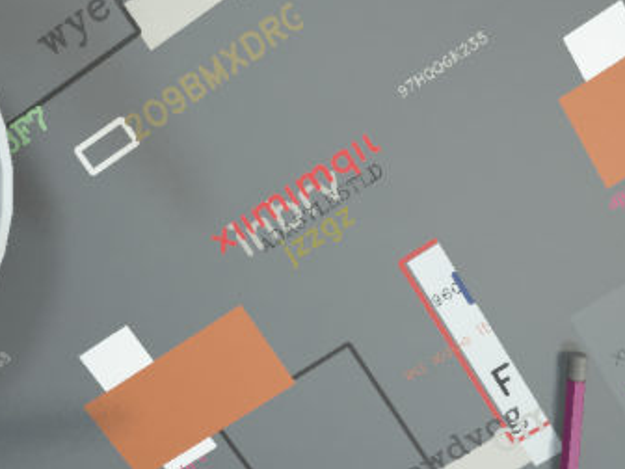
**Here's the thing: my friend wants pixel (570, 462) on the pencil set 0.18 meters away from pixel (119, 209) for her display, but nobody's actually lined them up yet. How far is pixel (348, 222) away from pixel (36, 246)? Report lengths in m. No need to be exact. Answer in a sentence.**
My estimate is 0.12 meters.

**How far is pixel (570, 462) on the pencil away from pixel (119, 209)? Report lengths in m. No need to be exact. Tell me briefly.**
Around 0.21 meters.

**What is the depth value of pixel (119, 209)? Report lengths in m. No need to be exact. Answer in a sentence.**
That's 0.25 meters.

